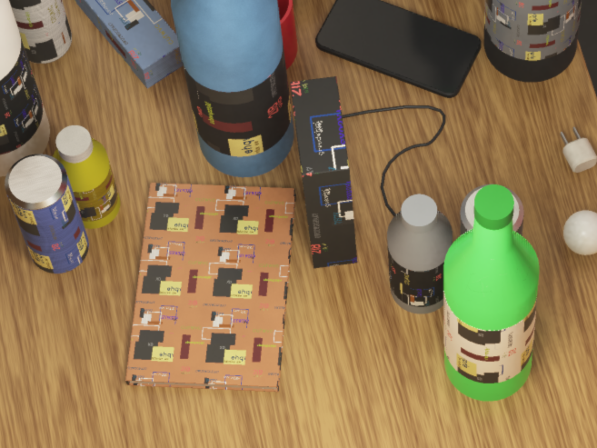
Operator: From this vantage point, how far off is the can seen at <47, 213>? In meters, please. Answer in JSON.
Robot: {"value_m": 1.83}
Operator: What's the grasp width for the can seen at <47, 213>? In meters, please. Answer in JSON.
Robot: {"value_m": 0.05}
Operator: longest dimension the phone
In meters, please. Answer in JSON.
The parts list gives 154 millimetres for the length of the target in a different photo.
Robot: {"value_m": 0.15}
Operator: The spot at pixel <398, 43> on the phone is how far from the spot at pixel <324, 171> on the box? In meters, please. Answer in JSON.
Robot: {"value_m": 0.29}
